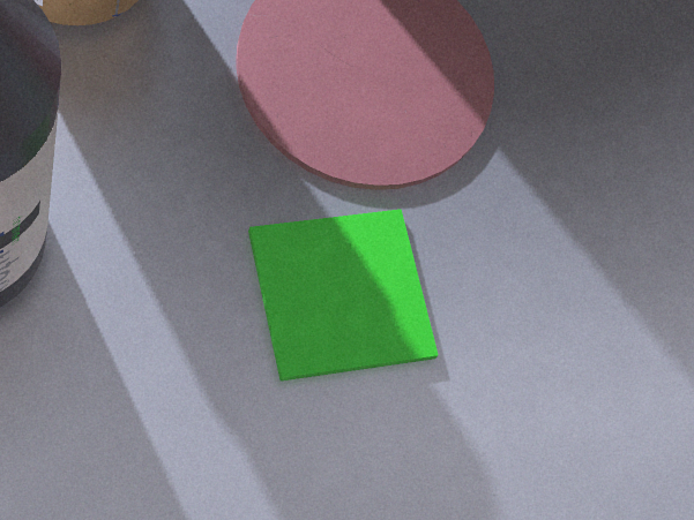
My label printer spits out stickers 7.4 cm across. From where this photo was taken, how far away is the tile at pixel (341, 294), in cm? Approximately 52.8 cm
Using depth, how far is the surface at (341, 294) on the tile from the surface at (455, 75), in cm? Approximately 10.4 cm
